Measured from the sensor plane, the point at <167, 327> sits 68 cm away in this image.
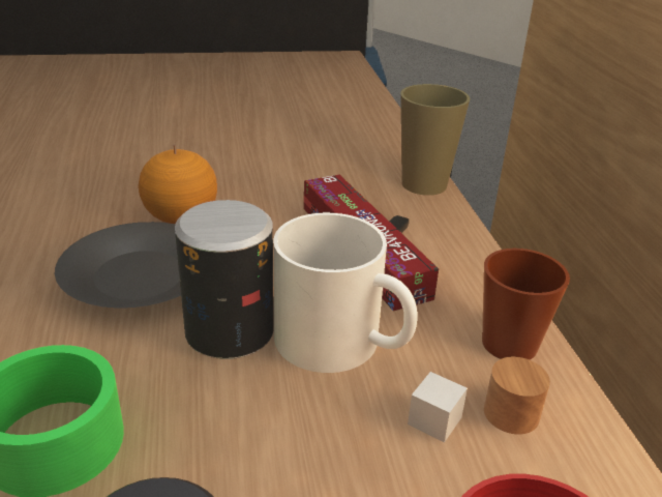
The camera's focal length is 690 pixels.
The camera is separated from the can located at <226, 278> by 58.9 cm.
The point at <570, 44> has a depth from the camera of 140.3 cm.
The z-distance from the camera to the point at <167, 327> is 68 cm.
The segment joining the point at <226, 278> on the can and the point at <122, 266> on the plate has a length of 22.1 cm.
